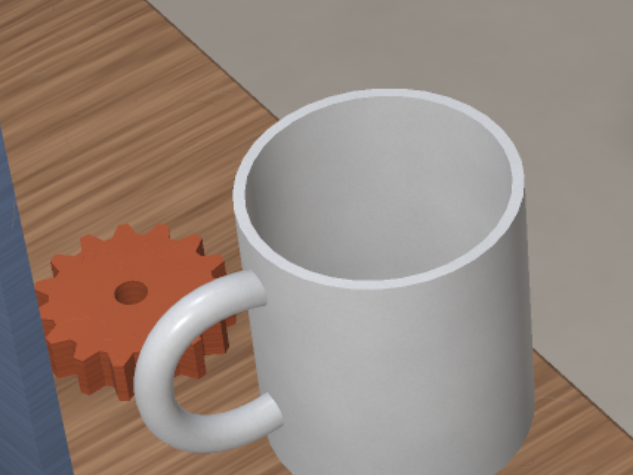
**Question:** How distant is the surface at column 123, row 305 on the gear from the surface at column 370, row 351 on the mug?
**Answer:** ~0.107 metres

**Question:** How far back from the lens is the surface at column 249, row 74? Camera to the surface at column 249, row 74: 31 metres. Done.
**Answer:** It looks closer to 2.213 metres, so I'd double-check that 31 metres.

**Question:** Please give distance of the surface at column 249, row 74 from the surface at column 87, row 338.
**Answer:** ~1.395 metres

